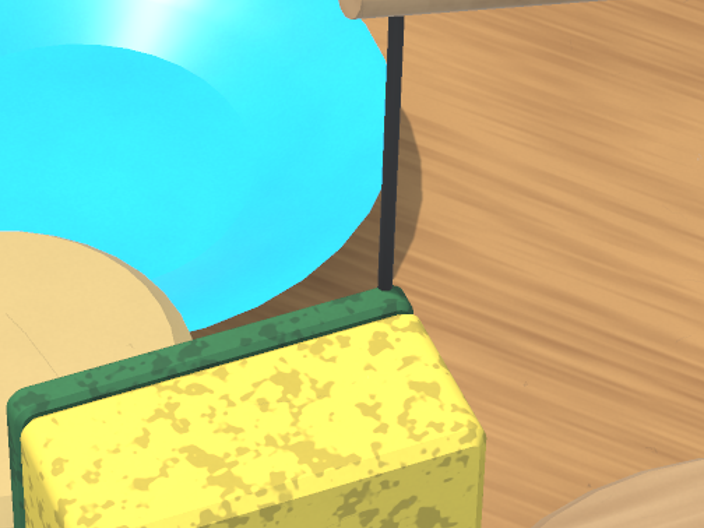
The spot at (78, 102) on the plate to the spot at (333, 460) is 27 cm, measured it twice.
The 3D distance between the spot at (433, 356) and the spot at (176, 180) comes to 24 cm.
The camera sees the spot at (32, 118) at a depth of 79 cm.
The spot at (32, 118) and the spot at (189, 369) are 25 cm apart.
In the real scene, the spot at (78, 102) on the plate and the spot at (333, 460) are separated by 27 cm, point to point.
